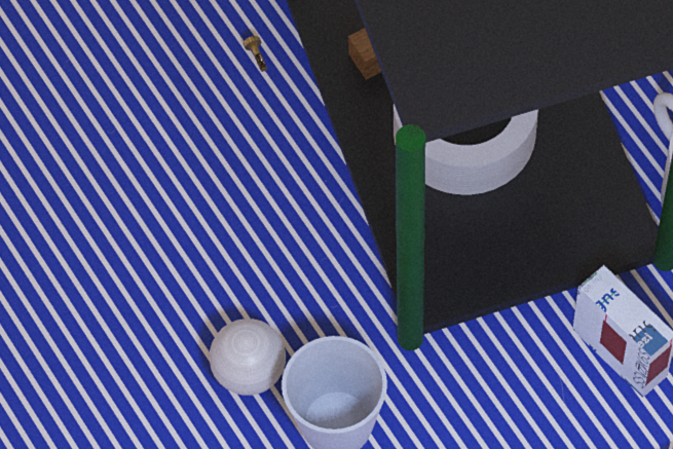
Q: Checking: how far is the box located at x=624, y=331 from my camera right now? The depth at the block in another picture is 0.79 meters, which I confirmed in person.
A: Around 1.97 meters.
